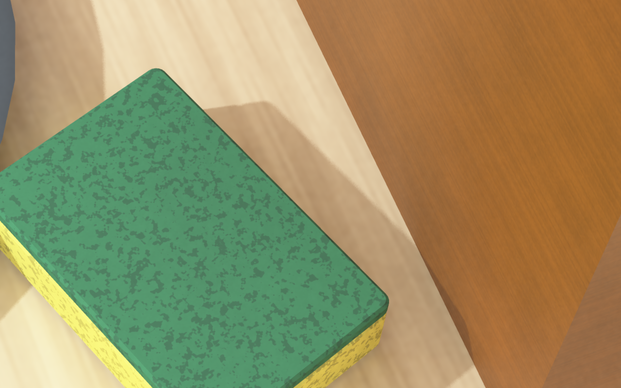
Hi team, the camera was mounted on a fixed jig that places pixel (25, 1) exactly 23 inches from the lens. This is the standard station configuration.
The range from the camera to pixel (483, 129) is 18.4 inches.
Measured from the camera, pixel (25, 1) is 23 inches away.
